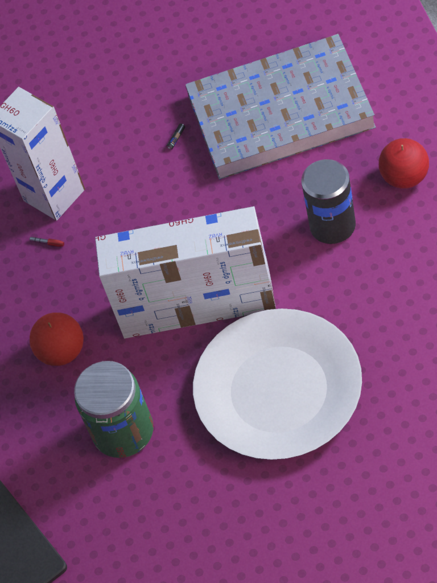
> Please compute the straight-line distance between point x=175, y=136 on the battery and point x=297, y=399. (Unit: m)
0.49
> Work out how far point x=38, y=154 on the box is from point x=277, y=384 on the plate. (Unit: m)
0.47
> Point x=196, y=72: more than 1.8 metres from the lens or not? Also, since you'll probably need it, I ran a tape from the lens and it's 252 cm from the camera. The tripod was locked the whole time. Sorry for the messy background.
Yes
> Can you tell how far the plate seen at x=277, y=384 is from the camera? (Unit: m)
2.21
